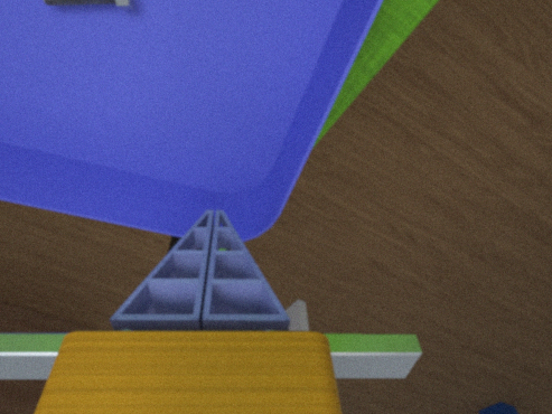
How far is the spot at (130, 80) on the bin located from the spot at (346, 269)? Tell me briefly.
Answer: About 57.4 in apart.
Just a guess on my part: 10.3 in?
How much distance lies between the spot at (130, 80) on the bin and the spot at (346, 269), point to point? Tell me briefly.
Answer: Close to 57.4 in.
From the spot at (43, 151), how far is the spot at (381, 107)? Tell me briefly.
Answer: Looks like 39.7 in.
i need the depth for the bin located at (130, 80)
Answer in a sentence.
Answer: The camera is 9.8 in from the bin located at (130, 80).
